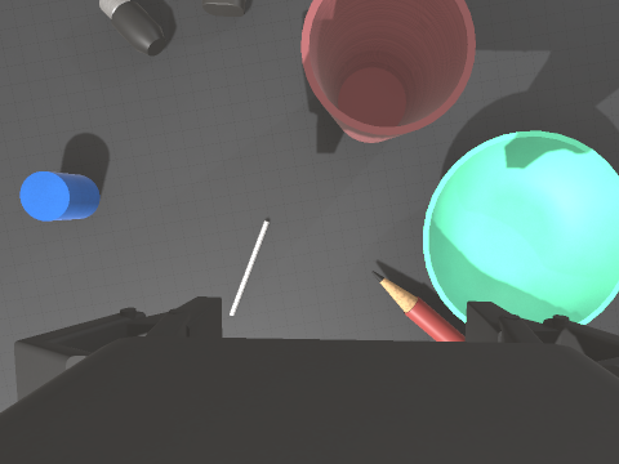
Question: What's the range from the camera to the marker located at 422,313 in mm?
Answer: 238 mm

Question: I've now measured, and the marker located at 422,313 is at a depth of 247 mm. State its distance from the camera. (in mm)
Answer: 247 mm

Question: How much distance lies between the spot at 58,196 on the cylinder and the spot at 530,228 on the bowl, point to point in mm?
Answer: 279 mm

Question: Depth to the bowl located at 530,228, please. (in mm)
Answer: 247 mm

